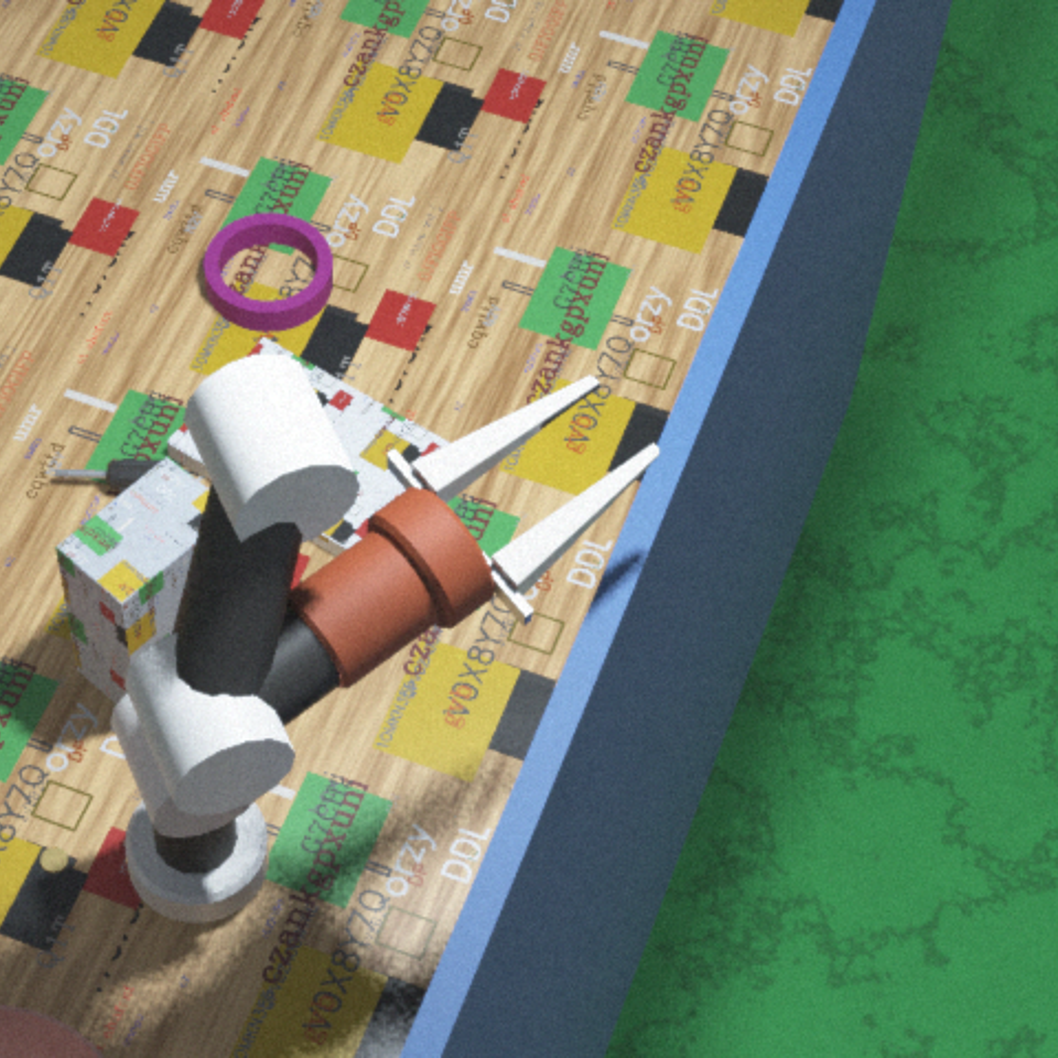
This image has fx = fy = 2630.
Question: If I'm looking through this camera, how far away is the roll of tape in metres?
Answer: Around 2 m.

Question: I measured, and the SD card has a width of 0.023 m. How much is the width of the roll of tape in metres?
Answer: My estimate is 0.1 m.

